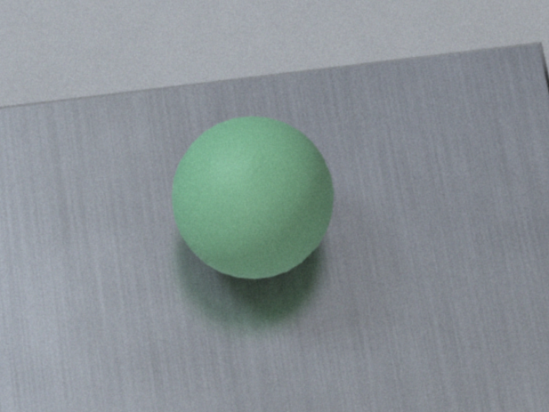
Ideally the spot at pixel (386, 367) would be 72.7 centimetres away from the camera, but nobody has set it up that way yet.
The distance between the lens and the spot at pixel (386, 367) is 80.5 centimetres.
